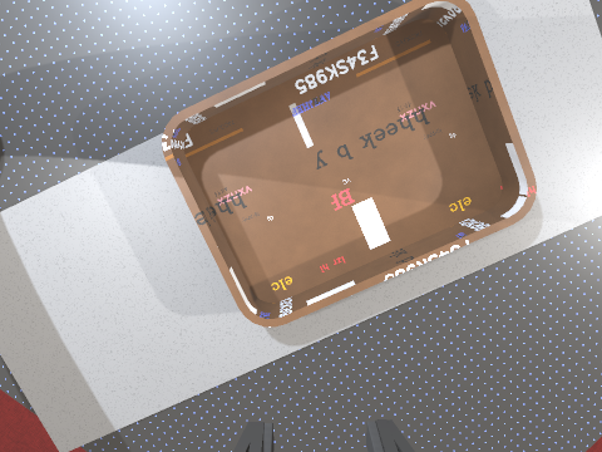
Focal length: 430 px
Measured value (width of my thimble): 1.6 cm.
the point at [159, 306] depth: 40 cm.
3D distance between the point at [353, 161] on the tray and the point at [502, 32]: 17 cm.
